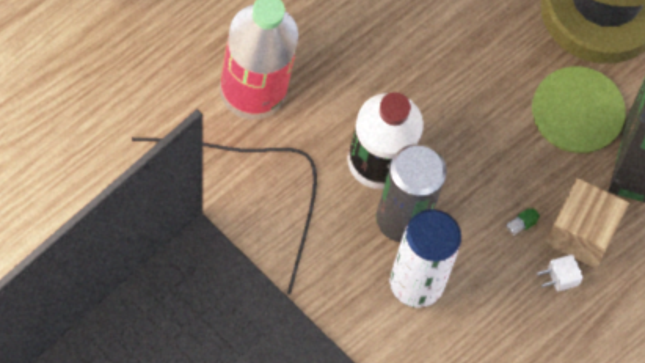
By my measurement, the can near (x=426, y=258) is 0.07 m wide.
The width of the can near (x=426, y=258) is 0.07 m.
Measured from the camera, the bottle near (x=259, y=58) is 4.34 m away.
